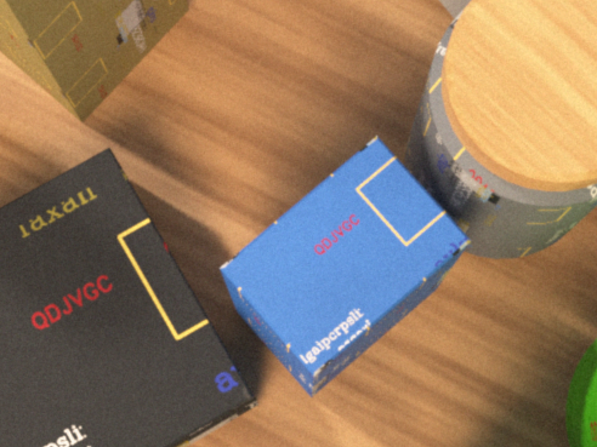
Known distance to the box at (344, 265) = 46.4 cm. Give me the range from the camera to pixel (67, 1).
49.8 cm from the camera.
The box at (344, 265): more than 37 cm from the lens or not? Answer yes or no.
yes
